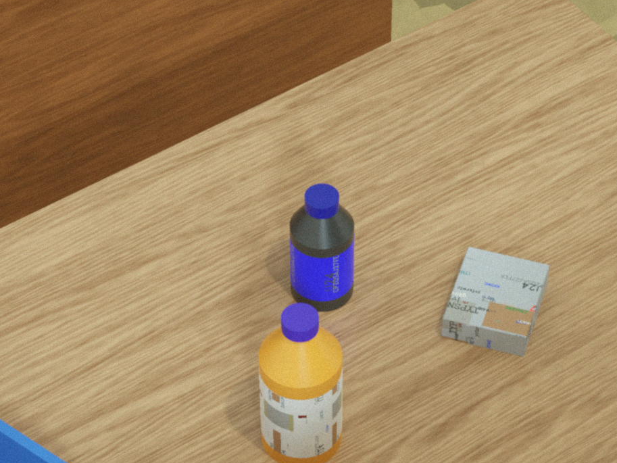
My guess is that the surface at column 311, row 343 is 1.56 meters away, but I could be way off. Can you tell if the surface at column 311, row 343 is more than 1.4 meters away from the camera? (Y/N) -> Y
